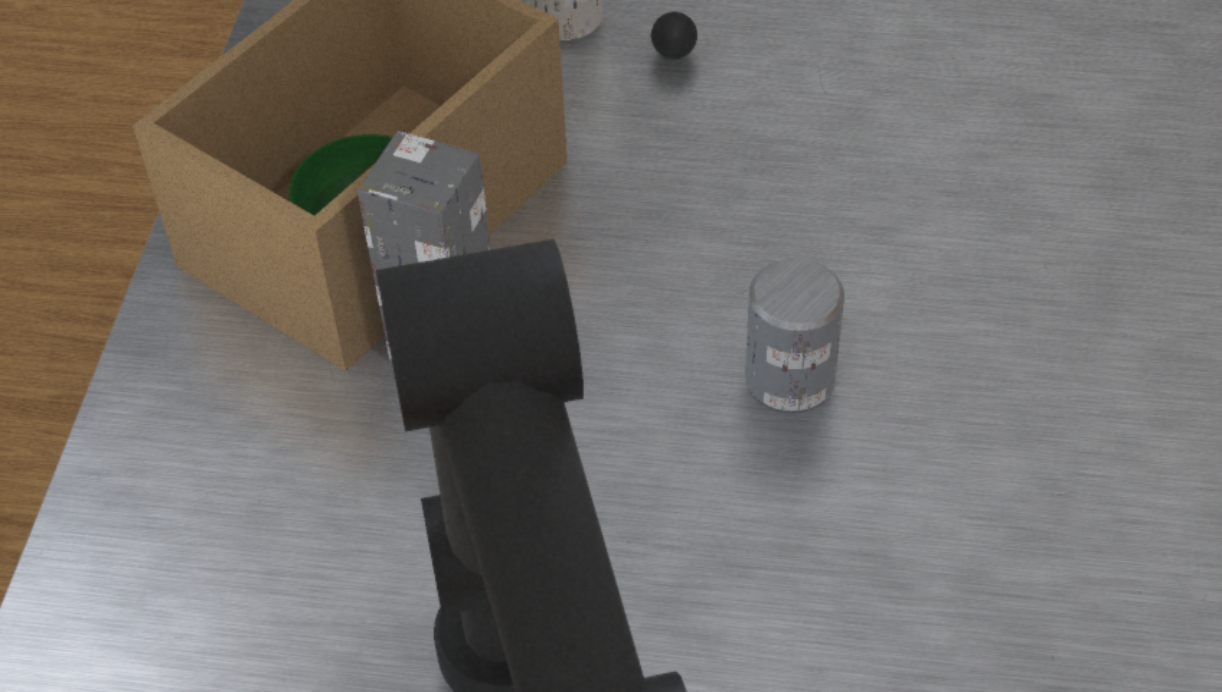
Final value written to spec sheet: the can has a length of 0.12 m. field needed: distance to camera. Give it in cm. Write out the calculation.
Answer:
True span = 12.0 cm, as given
Edge pixels: (790, 410), (798, 260)
Span in the image = √((798 - 790)² + (410 - 260)²) = 150 px
Focal length ≈ 1820 px
Distance from the camera = focal length × true span / span in the image = 1820 × 12.0 / 150 = 145.6 cm
